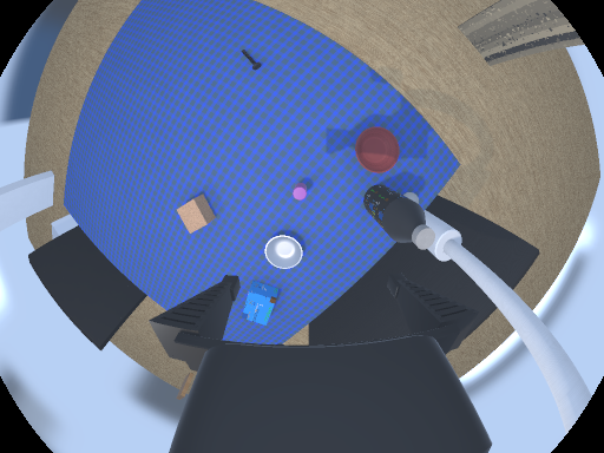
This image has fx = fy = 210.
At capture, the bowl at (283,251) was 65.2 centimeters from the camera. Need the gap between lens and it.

You said it's 65.2 centimeters.

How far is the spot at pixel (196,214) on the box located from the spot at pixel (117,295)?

It comes to 168.3 centimeters.

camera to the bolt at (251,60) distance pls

43.7 centimeters from the camera.

